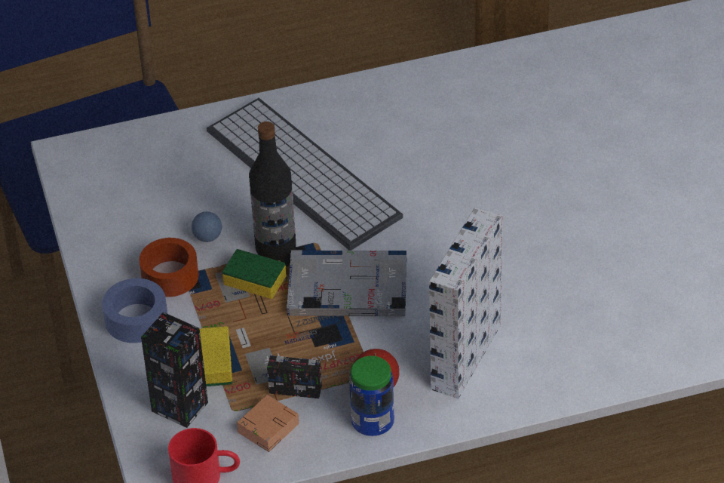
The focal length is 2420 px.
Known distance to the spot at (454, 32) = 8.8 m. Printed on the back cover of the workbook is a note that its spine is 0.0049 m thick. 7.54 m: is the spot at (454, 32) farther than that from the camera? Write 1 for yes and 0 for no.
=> 1
